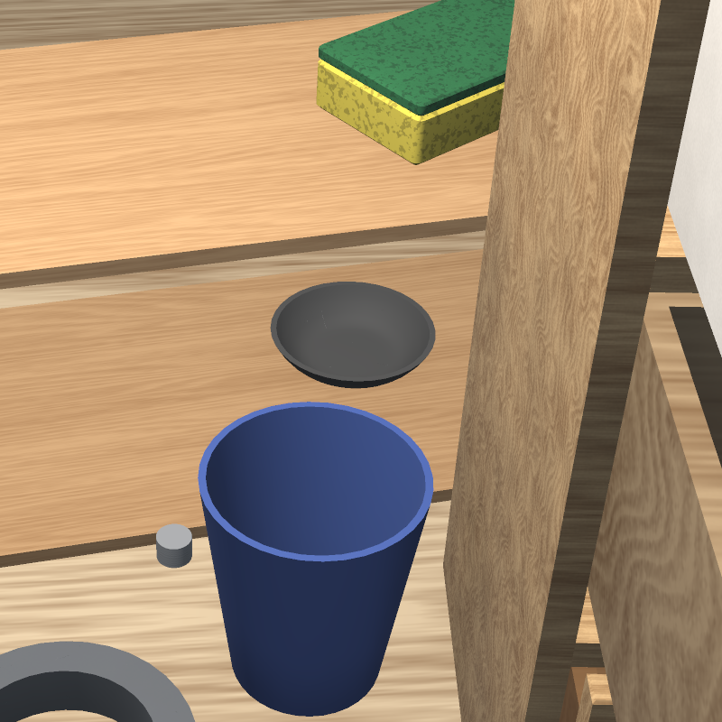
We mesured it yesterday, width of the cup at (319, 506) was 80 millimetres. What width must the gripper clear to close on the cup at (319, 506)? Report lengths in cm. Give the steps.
Actual size = 8.0 cm (as stated)
So the width is 8.0 cm.
